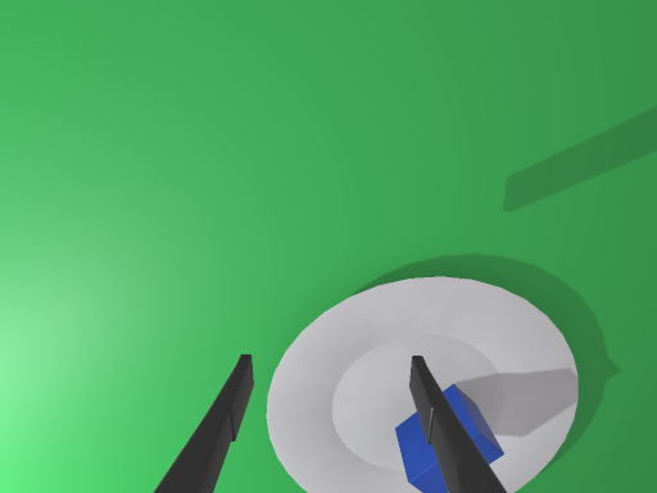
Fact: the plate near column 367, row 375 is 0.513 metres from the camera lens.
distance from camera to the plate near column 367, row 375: 0.513 metres
